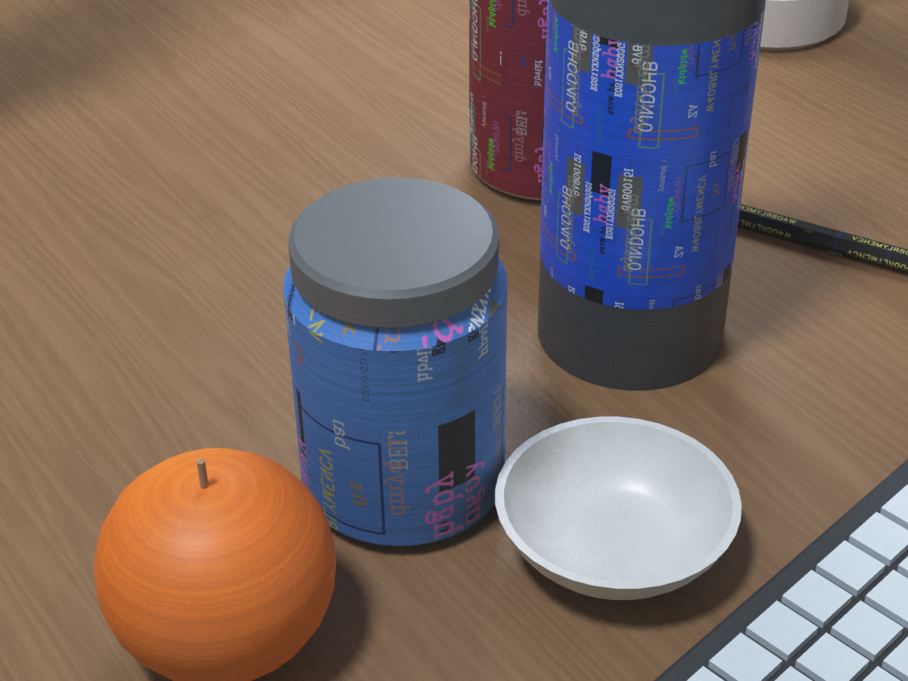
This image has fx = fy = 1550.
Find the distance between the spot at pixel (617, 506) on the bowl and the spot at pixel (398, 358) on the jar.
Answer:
approximately 11.5 cm
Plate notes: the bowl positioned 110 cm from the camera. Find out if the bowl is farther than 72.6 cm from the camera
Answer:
yes
